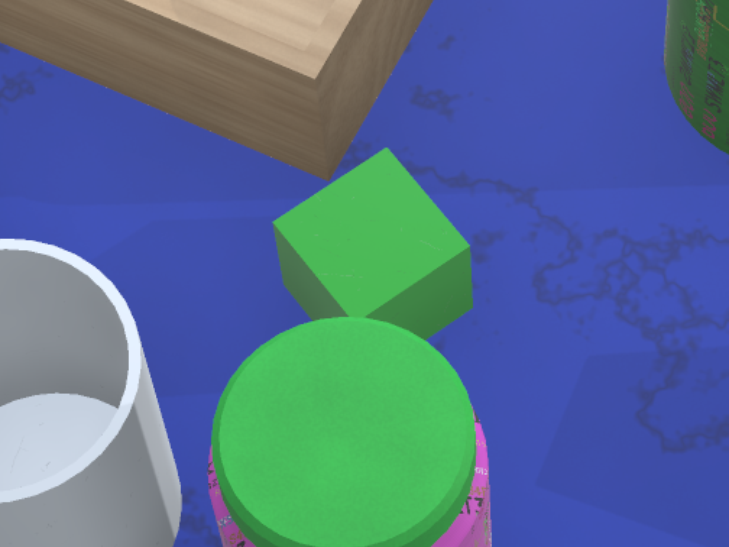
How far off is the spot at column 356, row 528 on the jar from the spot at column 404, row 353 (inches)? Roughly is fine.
2 in
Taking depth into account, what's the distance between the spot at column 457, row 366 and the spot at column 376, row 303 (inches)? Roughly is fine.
2 in
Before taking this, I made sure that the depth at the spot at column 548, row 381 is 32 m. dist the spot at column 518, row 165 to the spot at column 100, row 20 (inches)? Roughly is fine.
5 in
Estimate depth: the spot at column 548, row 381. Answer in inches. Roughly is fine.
32 m can't be right. It looks like about 32 in.
